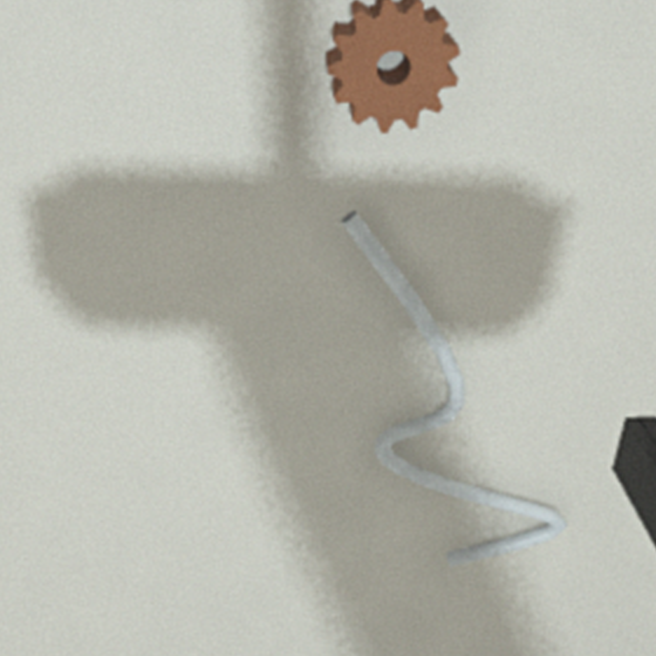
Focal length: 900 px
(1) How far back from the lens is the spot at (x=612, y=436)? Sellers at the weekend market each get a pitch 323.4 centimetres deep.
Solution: 37.9 centimetres
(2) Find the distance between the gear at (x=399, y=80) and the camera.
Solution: 28.7 centimetres
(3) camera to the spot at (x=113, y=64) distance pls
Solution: 29.8 centimetres
